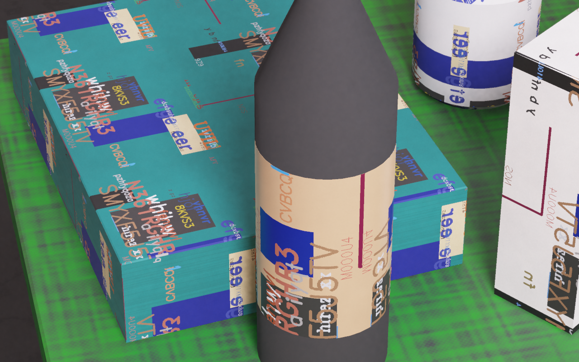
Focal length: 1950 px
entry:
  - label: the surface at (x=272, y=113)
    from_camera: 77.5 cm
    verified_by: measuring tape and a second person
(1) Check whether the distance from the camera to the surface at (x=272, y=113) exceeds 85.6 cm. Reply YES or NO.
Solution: NO.
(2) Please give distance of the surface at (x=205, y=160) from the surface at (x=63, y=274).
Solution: I get 8.6 cm.
